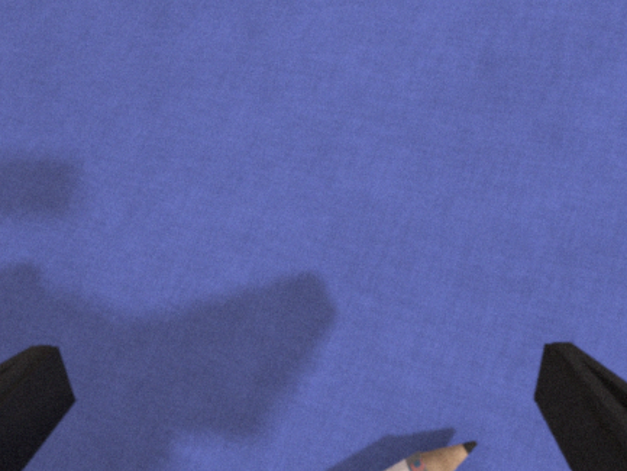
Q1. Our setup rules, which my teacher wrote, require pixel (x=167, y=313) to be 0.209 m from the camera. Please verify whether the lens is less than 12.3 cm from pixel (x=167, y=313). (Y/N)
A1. N

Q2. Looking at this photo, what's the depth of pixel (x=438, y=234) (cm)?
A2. 17.2 cm

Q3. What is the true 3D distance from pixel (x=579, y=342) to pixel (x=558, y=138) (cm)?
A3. 7.7 cm

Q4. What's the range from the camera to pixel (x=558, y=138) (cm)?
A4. 17.1 cm

